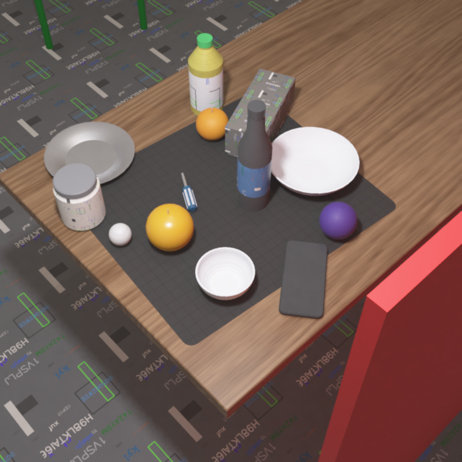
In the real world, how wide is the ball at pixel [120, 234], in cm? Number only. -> 3.8
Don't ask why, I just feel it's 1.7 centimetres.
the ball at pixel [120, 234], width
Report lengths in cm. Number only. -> 3.8
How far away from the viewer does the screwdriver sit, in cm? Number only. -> 125.5
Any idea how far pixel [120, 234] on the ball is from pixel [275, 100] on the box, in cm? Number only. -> 41.4
